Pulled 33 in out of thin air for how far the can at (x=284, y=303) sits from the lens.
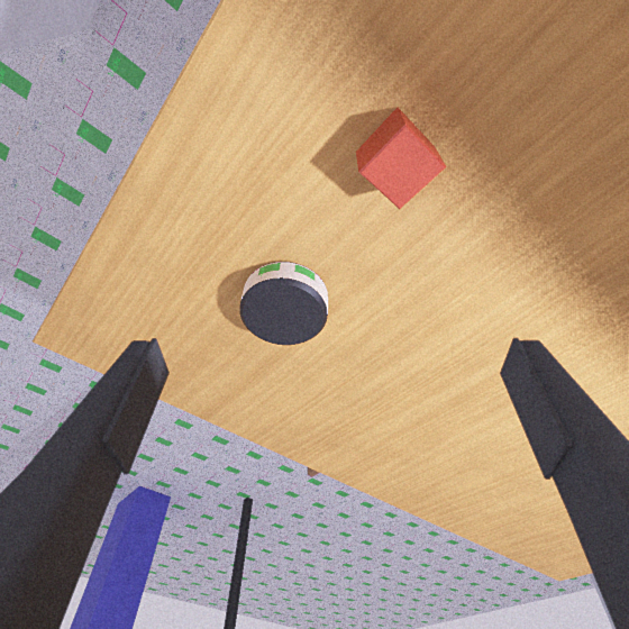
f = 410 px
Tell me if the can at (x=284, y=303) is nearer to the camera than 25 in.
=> Yes
